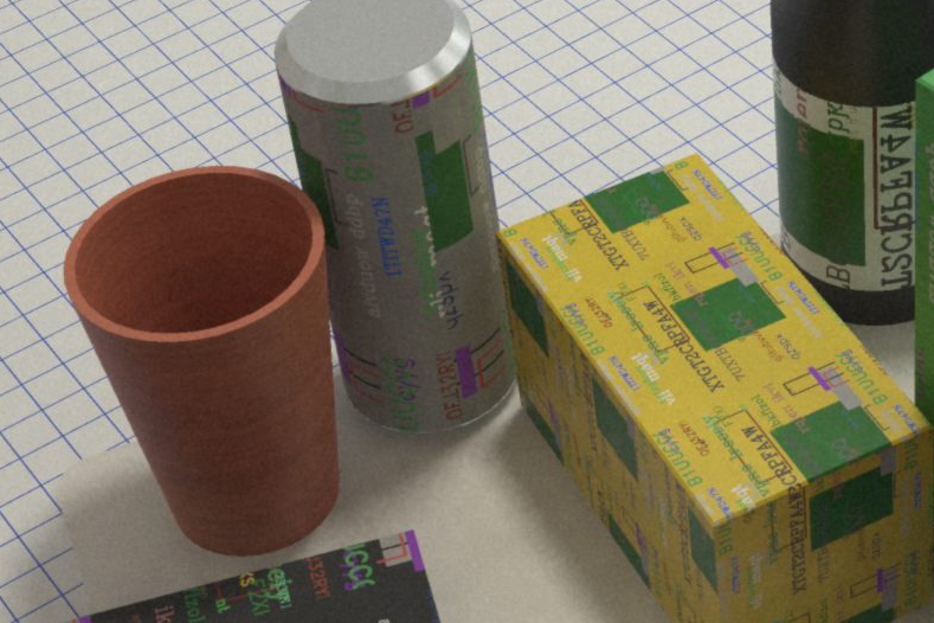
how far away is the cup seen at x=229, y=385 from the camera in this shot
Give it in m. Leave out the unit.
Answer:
0.66
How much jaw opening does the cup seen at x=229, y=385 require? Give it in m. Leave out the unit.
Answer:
0.06
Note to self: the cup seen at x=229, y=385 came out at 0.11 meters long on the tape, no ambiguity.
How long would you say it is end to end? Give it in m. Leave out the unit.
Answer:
0.11
